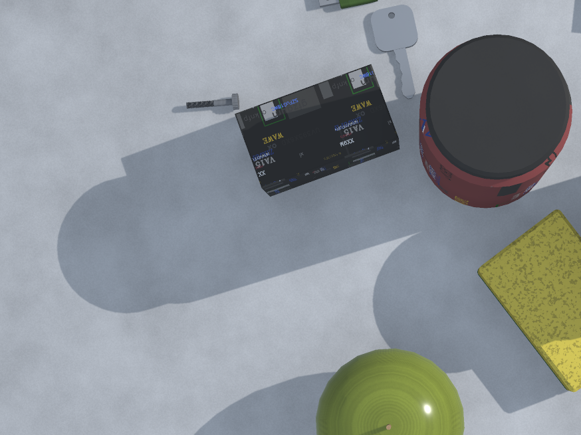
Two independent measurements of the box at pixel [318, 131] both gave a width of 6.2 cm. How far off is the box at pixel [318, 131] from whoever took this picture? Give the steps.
Real size ≈ 6.2 cm (from the question)
Endpoints: (303, 89), (333, 173)
Size in the image = √((333 − 303)² + (173 − 89)²) = 89 px
Focal length ≈ 1490 px
Depth = focal length × real size ÷ size in the image = 1490 × 6.2 ÷ 89 = 103.8 cm
